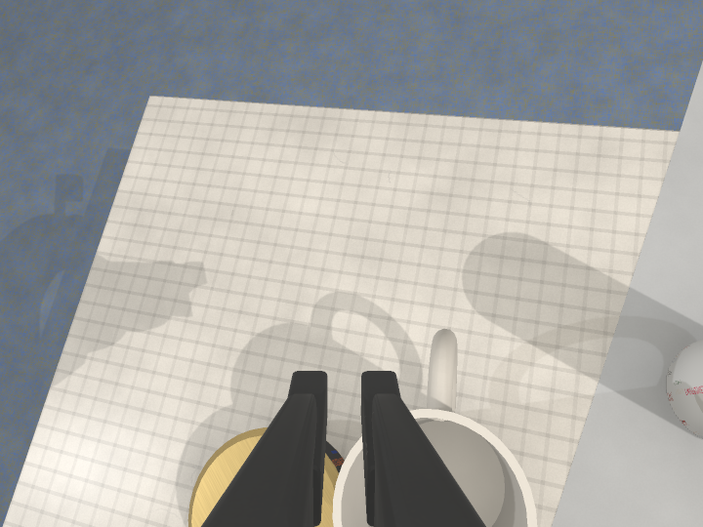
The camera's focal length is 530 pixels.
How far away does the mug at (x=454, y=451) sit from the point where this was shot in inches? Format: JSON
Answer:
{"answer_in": 11}
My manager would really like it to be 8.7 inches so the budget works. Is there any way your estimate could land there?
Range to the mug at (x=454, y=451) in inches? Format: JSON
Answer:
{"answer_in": 11}
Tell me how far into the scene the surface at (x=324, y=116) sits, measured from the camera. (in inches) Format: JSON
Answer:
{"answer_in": 14.3}
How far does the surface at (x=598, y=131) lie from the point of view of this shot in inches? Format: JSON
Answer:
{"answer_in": 12.6}
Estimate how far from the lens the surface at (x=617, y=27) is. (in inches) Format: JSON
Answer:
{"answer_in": 40.2}
